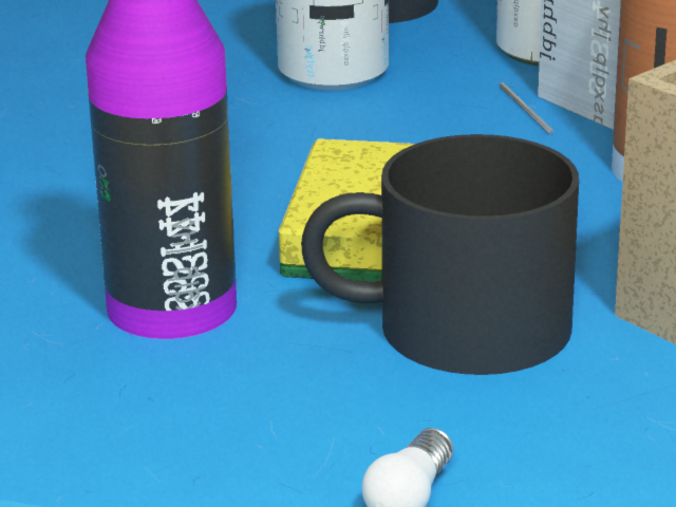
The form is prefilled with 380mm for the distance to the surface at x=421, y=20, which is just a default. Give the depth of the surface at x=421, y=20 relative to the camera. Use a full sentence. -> The depth of the surface at x=421, y=20 is 1235mm.
